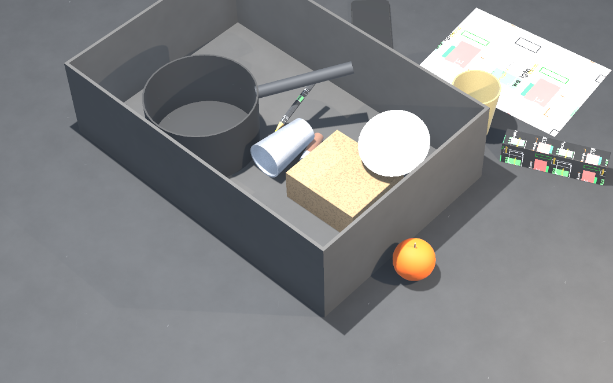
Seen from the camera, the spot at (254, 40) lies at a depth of 2.43 m.
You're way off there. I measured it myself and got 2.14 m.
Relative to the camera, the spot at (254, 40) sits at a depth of 2.14 m.
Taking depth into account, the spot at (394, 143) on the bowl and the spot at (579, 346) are 0.4 m apart.
